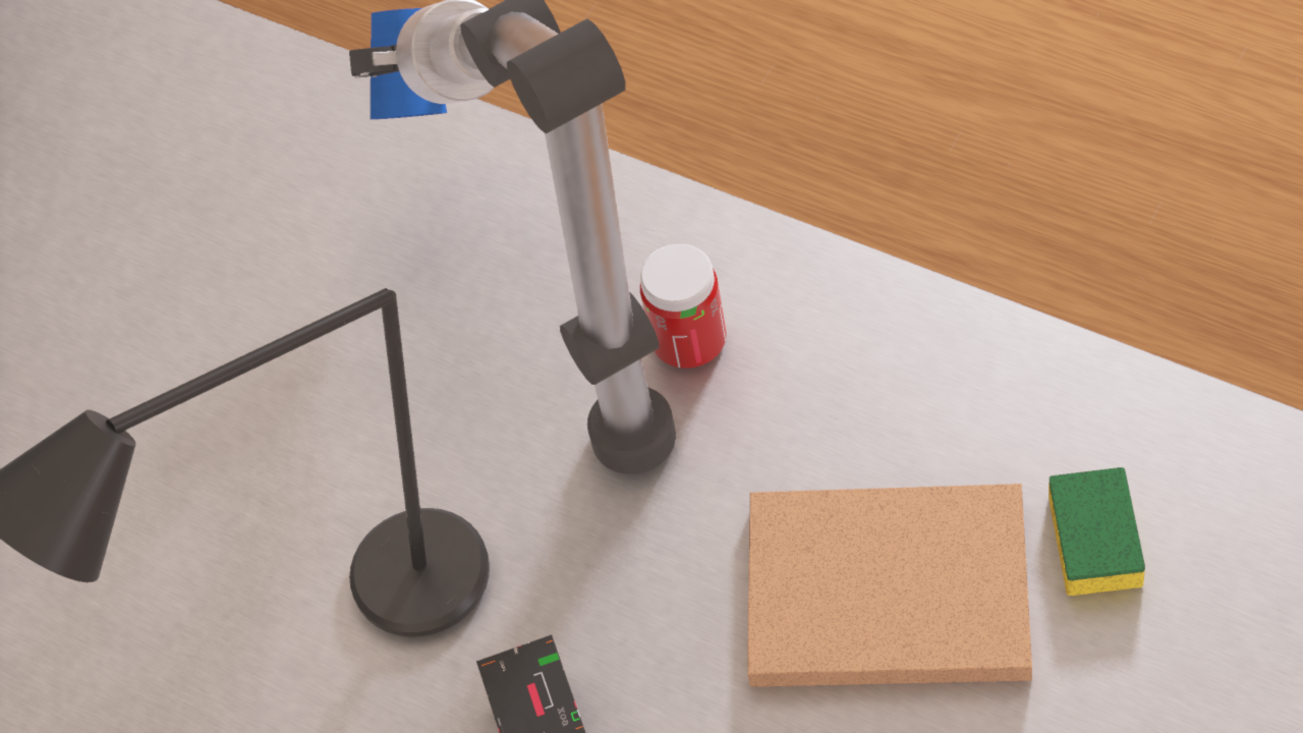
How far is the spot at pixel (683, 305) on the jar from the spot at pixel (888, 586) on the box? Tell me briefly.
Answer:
About 0.29 meters, straight-line.
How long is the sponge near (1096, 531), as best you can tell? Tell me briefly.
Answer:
0.1 meters, roughly.
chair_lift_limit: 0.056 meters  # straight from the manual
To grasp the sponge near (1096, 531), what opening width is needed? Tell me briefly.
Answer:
roughly 0.06 meters
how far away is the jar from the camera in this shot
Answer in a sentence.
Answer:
The camera is 2.04 meters from the jar.
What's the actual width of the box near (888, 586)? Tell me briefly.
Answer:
0.22 meters
